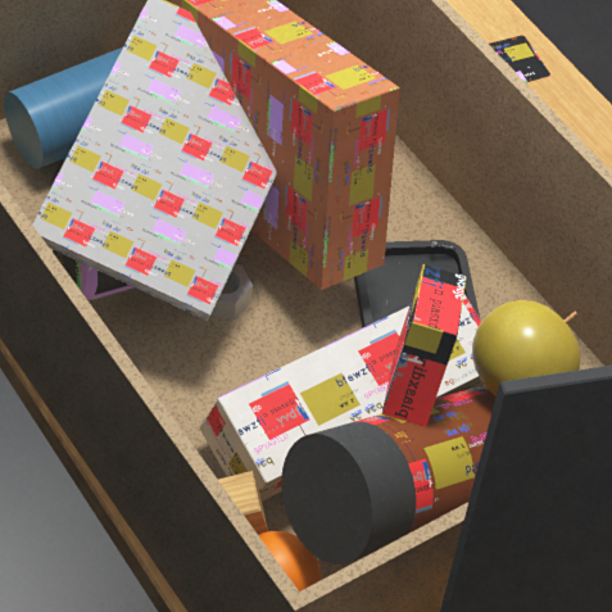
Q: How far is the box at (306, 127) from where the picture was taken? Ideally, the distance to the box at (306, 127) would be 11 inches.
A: 58.6 inches.
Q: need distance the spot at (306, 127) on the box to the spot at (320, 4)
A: 11.9 inches.
